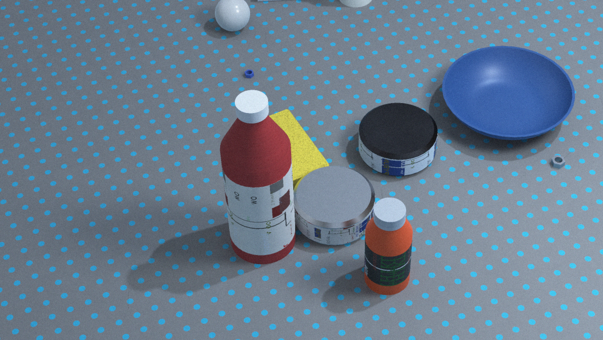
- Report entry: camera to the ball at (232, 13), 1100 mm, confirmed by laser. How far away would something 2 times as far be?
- 2200 mm
